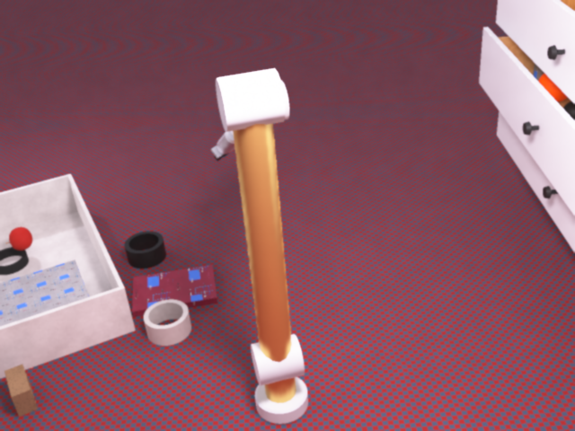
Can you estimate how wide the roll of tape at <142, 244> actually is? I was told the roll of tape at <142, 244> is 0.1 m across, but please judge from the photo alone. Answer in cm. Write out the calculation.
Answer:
Depth ≈ 171.8 cm
Opposite edges: (127, 254), (163, 245)
Apparent span = sqrt((163 - 127)^2 + (254 - 245)^2) = 37 px
Focal length ≈ 690 px
Actual span = depth * apparent span / focal length = 171.8 * 37 / 690 = 9.2 cm
